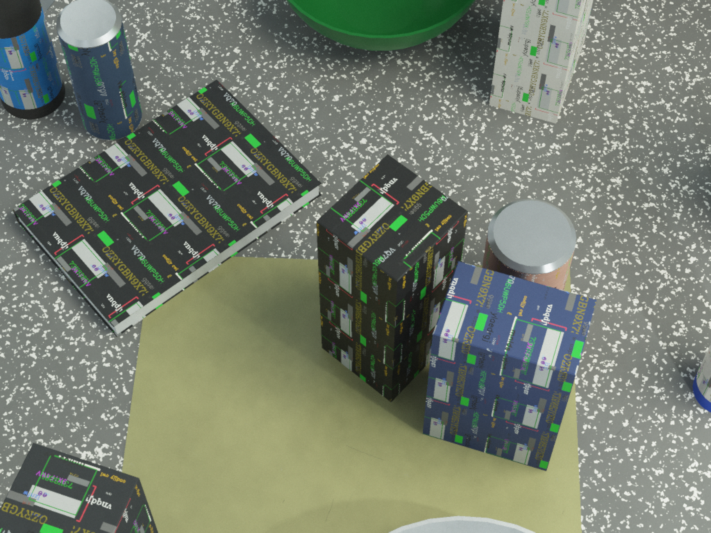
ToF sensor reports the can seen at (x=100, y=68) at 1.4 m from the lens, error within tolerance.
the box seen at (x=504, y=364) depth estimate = 1.158 m
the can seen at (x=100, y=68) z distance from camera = 1.4 m
